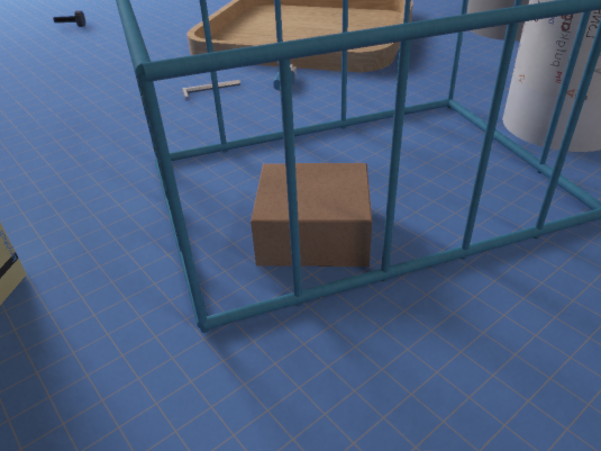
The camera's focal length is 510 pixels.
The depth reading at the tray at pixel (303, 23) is 64.5 cm.
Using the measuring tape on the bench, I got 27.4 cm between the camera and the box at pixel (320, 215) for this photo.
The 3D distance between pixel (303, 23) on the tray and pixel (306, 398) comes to 53.5 cm.
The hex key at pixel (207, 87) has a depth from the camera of 49.5 cm.
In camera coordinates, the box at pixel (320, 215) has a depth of 27.4 cm.
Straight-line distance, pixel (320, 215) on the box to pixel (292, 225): 4.2 cm.
